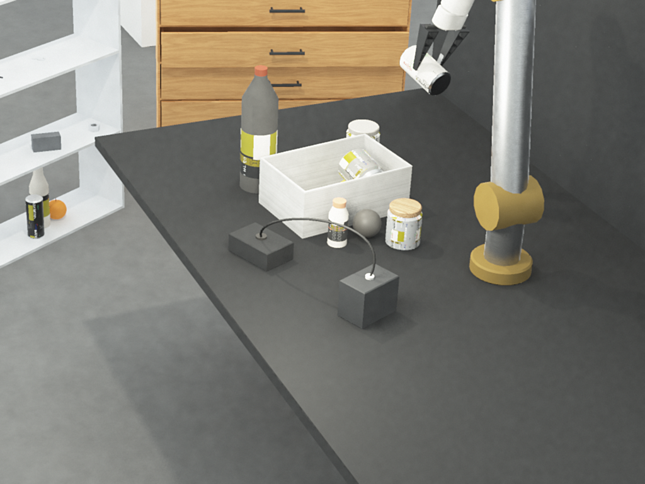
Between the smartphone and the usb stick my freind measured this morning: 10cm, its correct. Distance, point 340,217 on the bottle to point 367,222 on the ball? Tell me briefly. approx 8cm
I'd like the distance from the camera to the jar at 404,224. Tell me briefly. Roughly 320cm.
